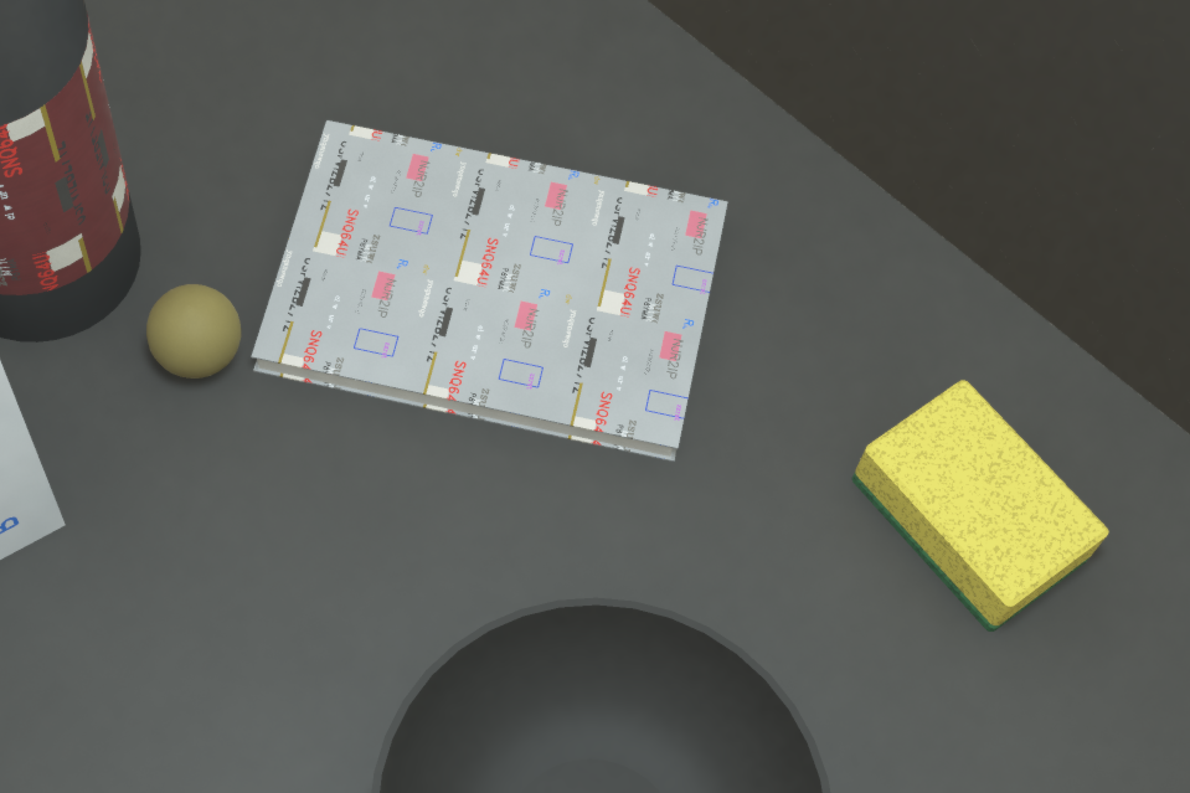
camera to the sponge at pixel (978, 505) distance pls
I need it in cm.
78.2 cm.
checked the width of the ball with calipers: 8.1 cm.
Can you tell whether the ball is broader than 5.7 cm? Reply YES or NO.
YES.
